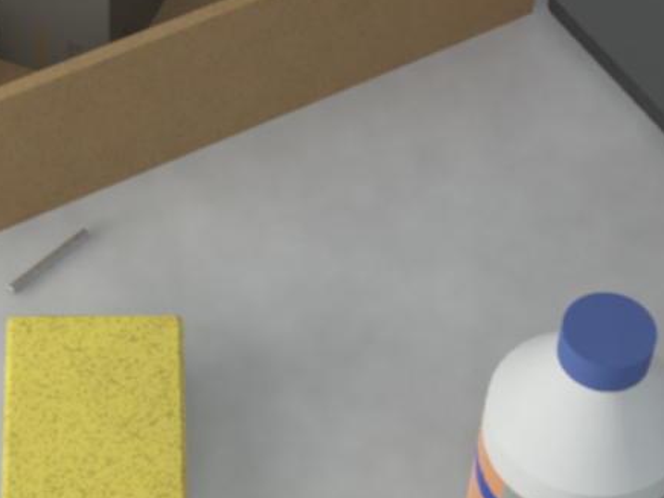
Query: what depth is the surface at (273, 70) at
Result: Close to 1004mm.
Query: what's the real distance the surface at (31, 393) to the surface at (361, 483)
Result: 126mm
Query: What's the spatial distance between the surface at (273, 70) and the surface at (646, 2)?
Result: Roughly 176mm in a straight line.
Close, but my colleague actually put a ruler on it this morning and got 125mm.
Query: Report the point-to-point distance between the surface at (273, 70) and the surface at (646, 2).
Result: I get 125mm.
